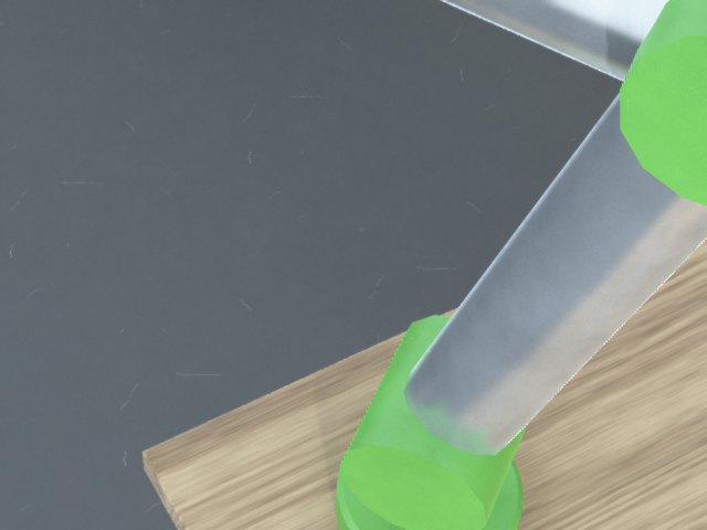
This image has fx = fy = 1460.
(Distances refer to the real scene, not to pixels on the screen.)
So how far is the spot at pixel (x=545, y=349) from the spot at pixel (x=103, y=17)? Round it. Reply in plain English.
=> The distance from the spot at pixel (x=545, y=349) to the spot at pixel (x=103, y=17) is 185cm.
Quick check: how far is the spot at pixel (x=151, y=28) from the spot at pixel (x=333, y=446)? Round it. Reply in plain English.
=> From the spot at pixel (x=151, y=28) to the spot at pixel (x=333, y=446) it is 154cm.
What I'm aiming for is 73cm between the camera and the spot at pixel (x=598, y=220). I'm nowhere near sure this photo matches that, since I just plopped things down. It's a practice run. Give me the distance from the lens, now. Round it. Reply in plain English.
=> Measured from the camera, the spot at pixel (x=598, y=220) is 67cm away.
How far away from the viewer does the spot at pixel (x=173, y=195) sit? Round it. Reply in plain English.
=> In camera coordinates, the spot at pixel (x=173, y=195) has a depth of 224cm.
